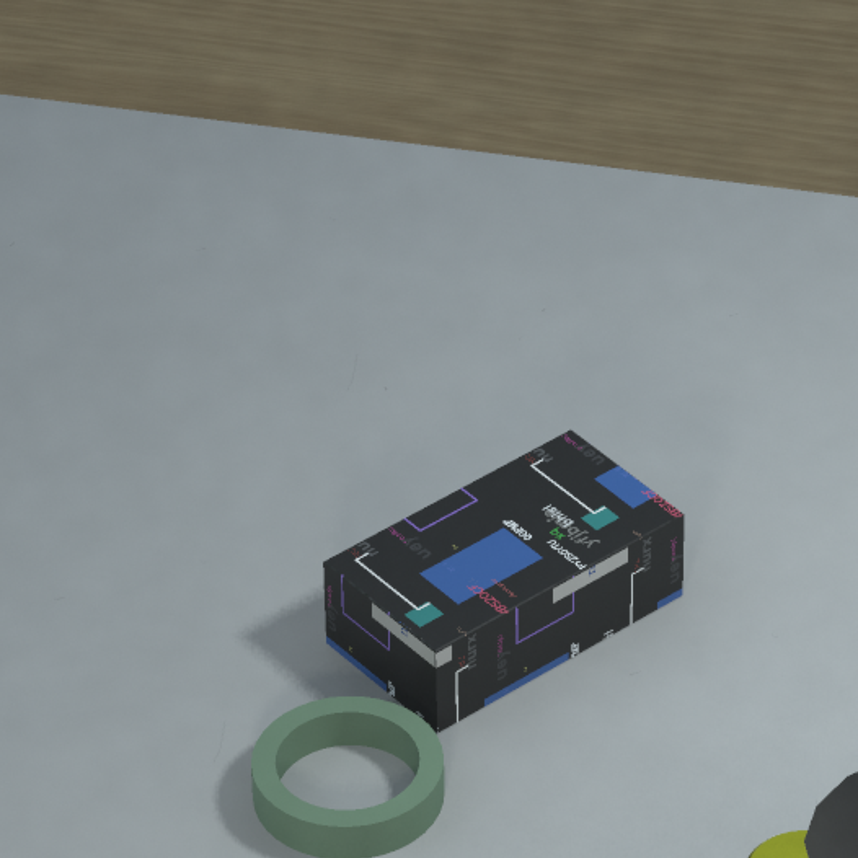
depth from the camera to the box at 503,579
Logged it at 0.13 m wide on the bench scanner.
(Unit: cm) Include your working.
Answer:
Real size ≈ 13.0 cm (your figure)
Edge pixels: (456, 491), (554, 665)
Size in pixels = √((554 − 456)² + (665 − 491)²) = 200 px
Focal length ≈ 5330 px
Distance from the camera = focal length × real size / size in pixels = 5330 × 13.0 / 200 = 346.4 cm
